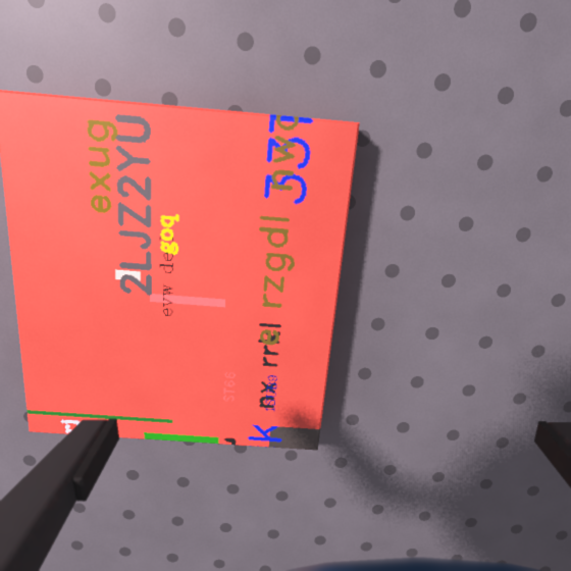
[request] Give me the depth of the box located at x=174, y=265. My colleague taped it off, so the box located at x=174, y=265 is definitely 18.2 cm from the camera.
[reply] 18.2 cm
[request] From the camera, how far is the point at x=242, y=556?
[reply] About 25.6 cm
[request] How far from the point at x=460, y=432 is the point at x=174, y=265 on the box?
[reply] About 16.4 cm
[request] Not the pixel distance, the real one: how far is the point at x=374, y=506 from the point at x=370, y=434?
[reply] About 4.6 cm
